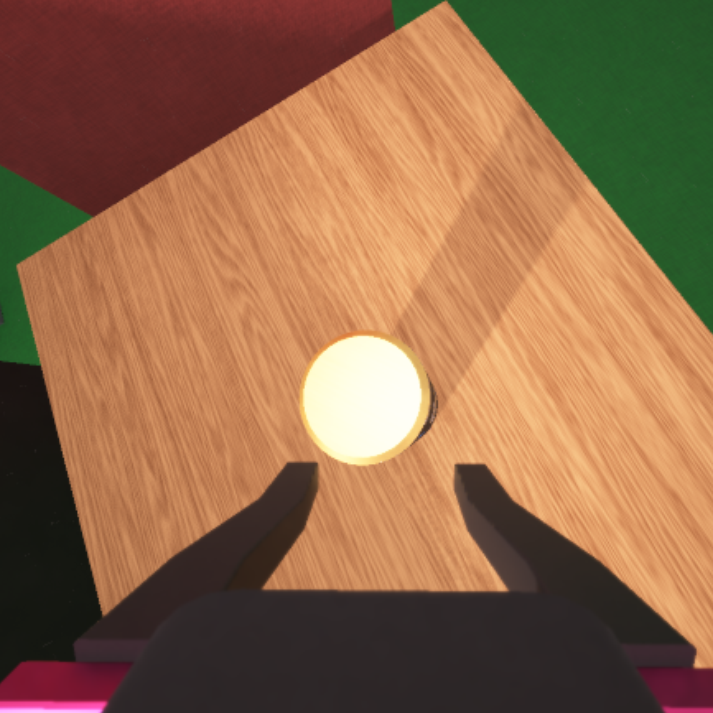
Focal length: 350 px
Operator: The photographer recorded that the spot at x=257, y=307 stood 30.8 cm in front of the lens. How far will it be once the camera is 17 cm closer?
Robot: 13.8 cm
